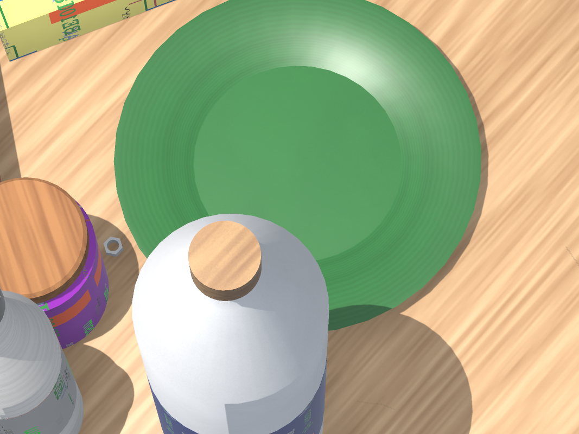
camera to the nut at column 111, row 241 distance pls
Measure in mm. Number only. 1193
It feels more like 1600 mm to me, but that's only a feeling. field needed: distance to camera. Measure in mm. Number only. 1193
